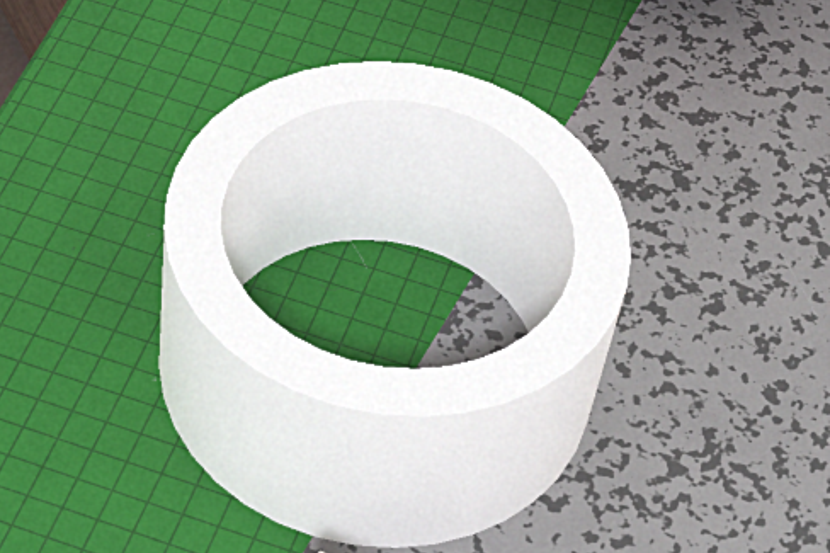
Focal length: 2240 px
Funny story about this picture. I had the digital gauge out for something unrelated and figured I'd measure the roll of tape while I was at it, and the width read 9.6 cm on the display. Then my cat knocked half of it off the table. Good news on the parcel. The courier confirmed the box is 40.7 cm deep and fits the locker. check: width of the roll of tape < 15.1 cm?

Yes.

